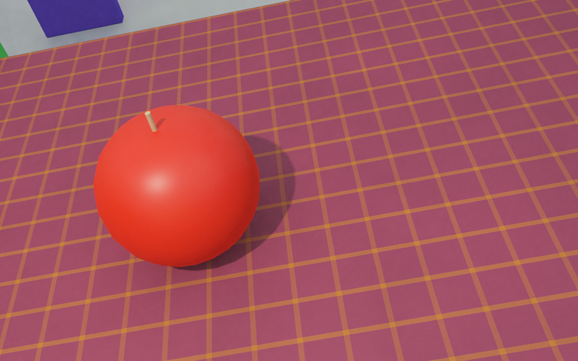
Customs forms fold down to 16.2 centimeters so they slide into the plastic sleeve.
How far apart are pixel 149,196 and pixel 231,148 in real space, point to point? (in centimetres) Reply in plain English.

About 4.4 centimeters apart.

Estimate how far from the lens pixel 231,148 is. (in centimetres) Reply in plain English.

About 28.7 centimeters from the camera.

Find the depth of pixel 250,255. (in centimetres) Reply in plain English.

Around 32 centimeters.

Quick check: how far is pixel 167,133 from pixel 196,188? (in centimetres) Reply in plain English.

Roughly 3 centimeters in a straight line.

